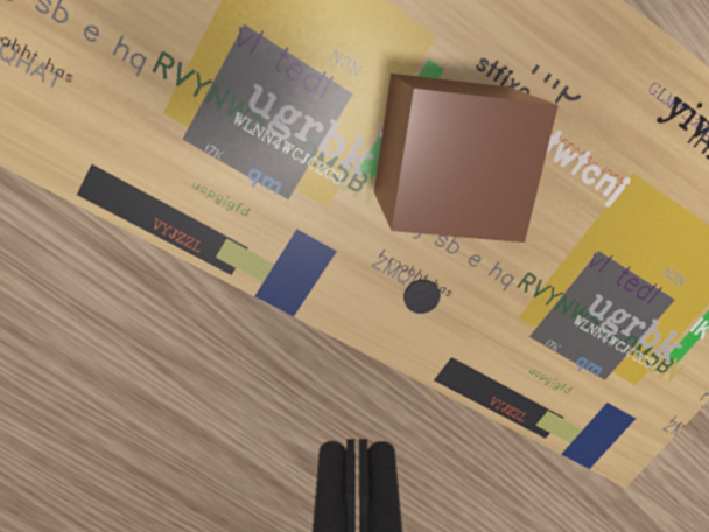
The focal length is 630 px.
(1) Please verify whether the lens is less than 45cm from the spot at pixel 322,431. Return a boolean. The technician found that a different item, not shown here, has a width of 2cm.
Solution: True.
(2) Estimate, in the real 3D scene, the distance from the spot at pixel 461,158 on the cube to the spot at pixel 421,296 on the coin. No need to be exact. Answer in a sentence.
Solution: Between the spot at pixel 461,158 on the cube and the spot at pixel 421,296 on the coin, the distance is 11cm.
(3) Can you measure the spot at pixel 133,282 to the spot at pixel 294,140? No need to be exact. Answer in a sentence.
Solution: The 3D distance between the spot at pixel 133,282 and the spot at pixel 294,140 comes to 11cm.
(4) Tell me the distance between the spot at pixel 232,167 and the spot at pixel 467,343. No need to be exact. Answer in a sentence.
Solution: A straight line from the spot at pixel 232,167 to the spot at pixel 467,343 would be 17cm long.
